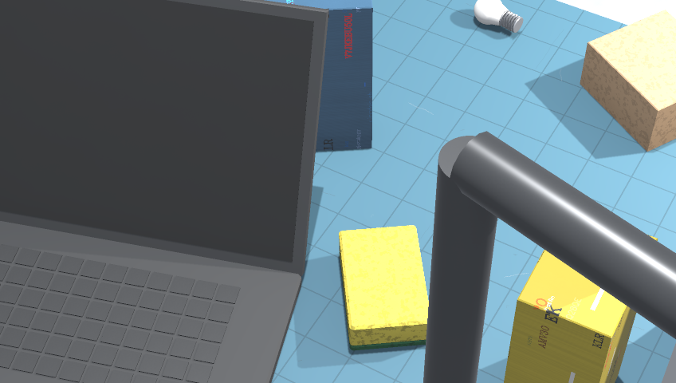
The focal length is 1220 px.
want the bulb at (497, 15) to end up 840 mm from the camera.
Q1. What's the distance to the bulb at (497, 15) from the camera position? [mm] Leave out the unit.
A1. 1175

